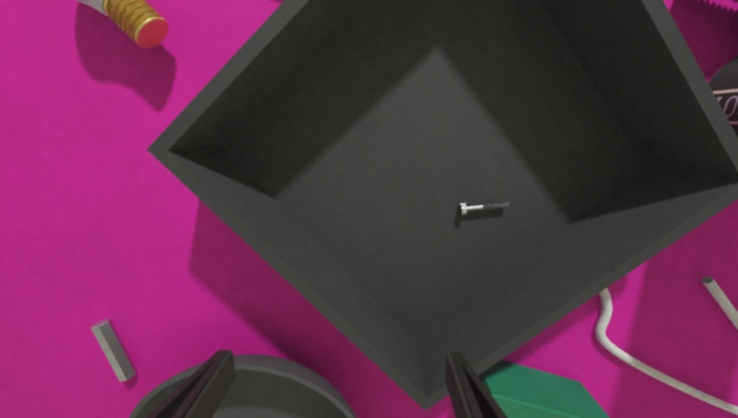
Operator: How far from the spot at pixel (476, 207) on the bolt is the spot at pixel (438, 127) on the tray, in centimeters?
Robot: Around 4.8 centimeters, point to point.
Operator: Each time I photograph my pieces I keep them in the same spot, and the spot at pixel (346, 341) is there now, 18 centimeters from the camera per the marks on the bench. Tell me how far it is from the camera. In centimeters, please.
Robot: It's 18 centimeters away.
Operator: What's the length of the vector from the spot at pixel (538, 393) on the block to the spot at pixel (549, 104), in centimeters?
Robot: It comes to 15 centimeters.
